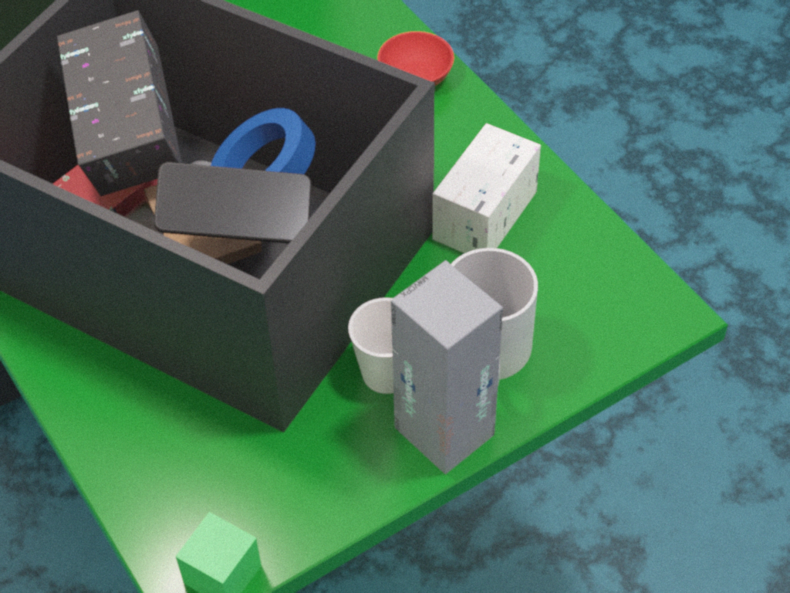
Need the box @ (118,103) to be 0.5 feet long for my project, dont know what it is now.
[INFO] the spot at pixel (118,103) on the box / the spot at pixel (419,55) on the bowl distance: 1.5 feet.
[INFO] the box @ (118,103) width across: 0.3 feet.
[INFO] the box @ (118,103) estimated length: 0.6 feet.
